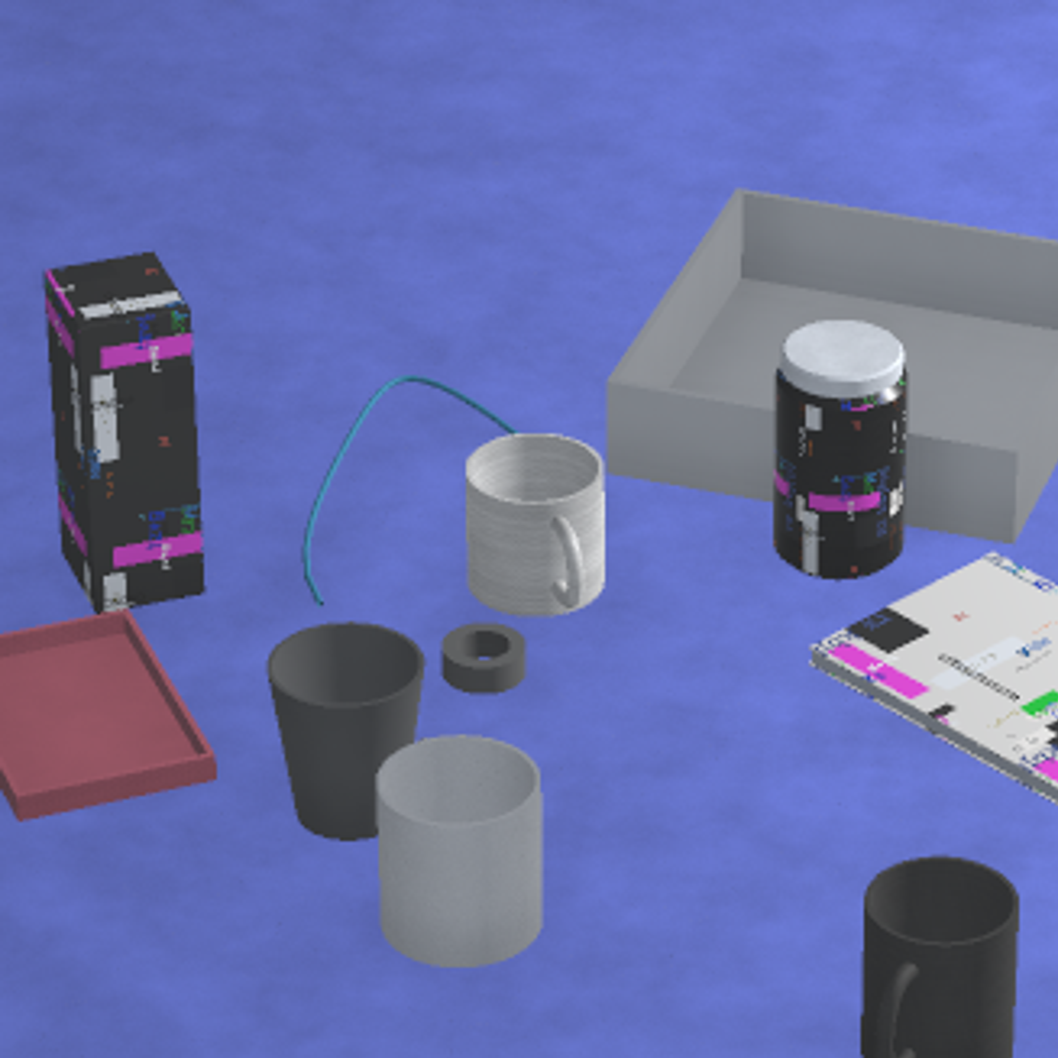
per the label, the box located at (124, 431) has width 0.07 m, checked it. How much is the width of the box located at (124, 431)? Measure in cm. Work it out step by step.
Actual size ≈ 7.0 cm (your figure)
So the width is 7.0 cm.
